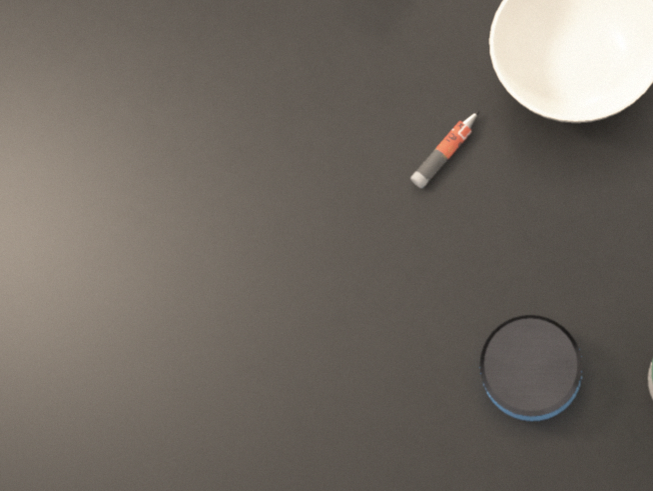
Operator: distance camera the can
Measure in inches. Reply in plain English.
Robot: The z-distance from the camera to the can is 39 in.
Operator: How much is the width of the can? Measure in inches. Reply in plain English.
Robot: In reality, the can is 3.3 in wide.
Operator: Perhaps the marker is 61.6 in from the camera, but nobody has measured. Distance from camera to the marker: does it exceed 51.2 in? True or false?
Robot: false
